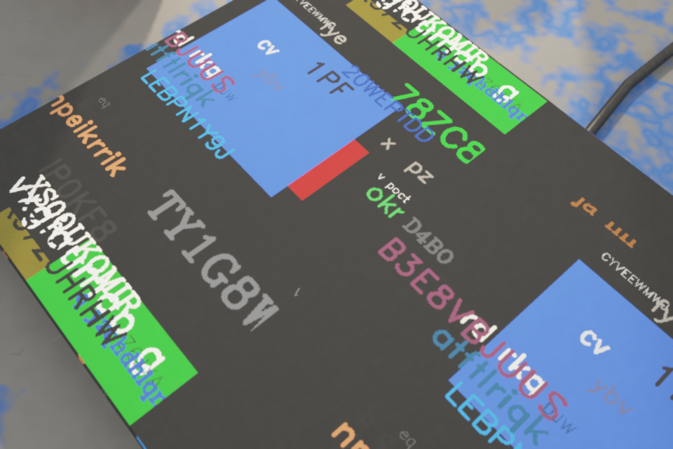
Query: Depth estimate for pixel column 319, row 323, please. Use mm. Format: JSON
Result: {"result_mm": 184}
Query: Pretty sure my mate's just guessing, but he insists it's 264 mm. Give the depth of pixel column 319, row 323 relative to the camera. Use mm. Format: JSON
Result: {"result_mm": 184}
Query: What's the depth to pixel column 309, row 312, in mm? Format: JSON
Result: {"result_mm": 185}
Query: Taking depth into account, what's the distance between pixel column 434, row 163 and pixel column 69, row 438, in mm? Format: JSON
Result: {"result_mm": 137}
